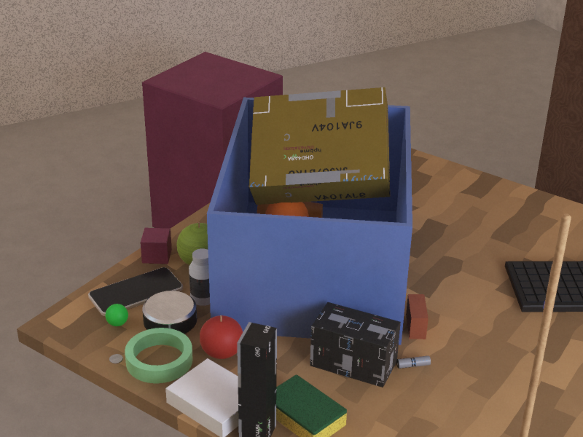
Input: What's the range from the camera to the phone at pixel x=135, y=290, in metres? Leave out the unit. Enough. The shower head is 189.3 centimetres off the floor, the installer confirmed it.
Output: 1.62
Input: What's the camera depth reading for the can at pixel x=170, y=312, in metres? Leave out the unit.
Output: 1.53
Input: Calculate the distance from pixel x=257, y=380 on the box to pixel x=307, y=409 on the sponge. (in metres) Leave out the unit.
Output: 0.12
